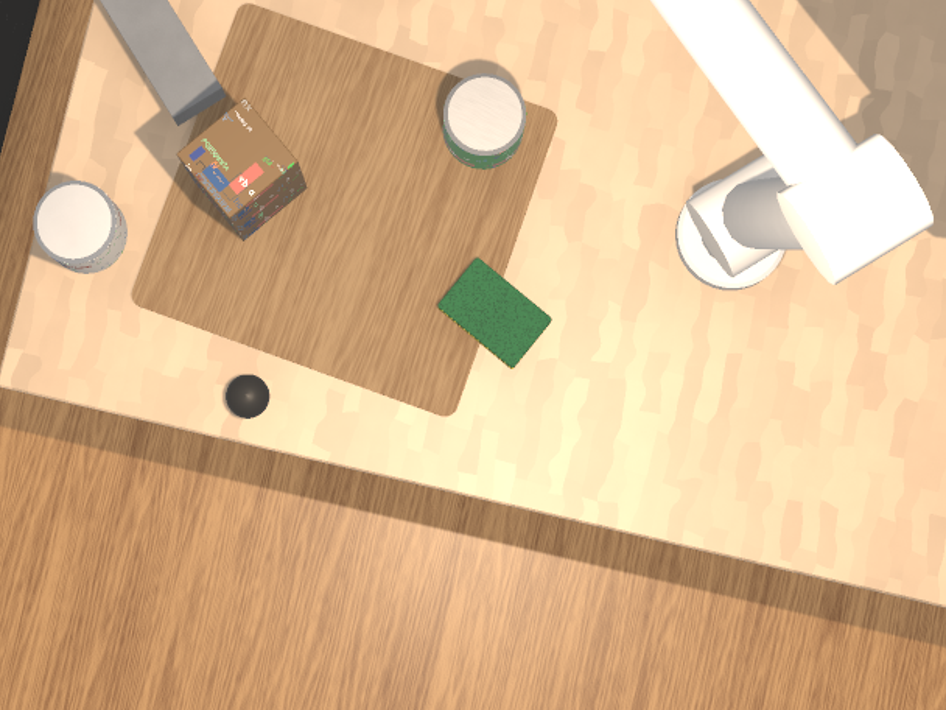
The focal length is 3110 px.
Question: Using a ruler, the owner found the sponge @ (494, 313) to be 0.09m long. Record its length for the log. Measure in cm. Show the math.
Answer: Physical size ≈ 9.0 cm (from the question)
Answer: 9.0 cm
